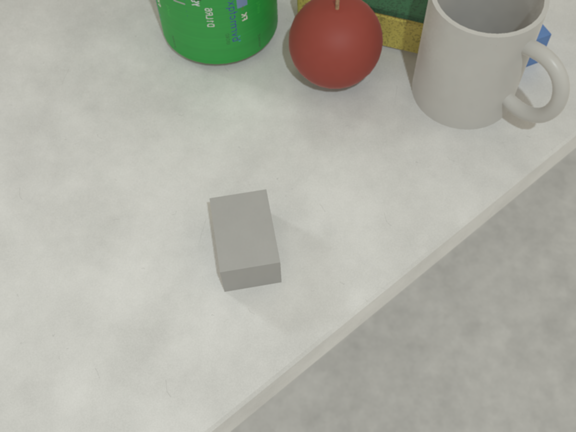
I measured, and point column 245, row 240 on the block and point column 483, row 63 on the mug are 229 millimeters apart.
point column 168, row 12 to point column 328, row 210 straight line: 226 millimeters
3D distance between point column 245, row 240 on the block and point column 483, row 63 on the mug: 229 millimeters
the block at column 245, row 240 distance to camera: 528 millimeters
